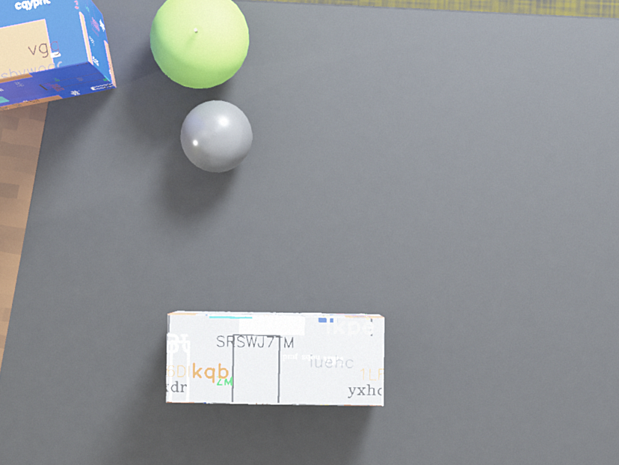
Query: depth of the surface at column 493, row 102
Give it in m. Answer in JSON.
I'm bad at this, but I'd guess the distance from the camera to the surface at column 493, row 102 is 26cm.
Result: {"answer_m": 1.32}
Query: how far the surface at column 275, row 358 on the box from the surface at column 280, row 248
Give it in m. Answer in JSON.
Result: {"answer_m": 0.13}
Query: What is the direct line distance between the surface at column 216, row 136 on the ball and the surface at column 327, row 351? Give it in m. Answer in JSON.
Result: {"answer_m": 0.19}
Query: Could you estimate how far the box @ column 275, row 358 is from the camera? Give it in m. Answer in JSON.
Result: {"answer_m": 1.22}
